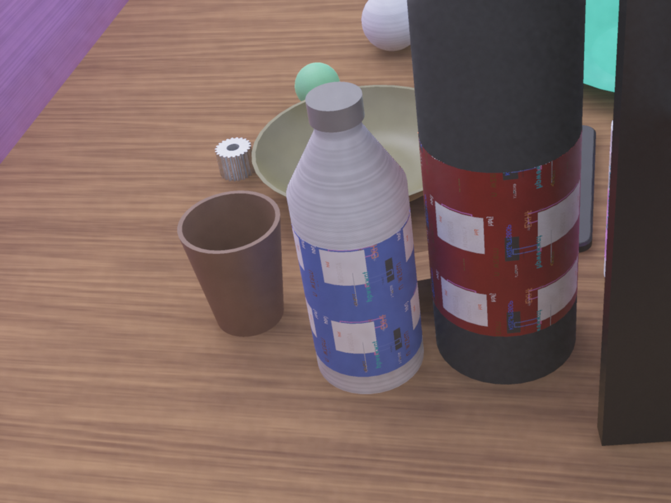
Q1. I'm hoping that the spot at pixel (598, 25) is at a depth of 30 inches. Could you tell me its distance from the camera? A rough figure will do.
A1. It's roughly 37 inches from the lens.

